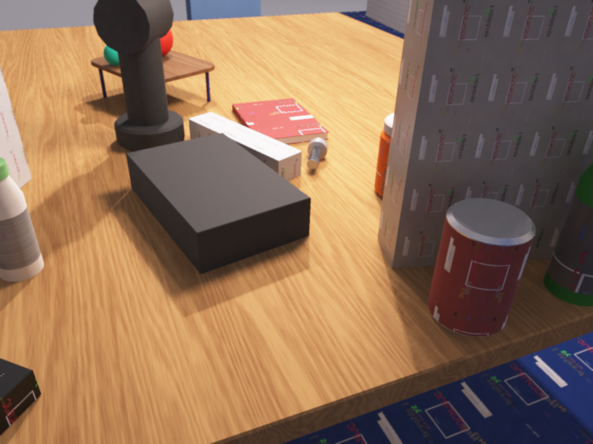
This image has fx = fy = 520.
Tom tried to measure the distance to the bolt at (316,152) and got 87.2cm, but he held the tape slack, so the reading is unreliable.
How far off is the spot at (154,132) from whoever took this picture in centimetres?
77.5cm

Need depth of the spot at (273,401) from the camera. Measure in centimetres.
40.8cm

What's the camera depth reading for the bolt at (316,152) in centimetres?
75.6cm

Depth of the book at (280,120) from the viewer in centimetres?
88.2cm

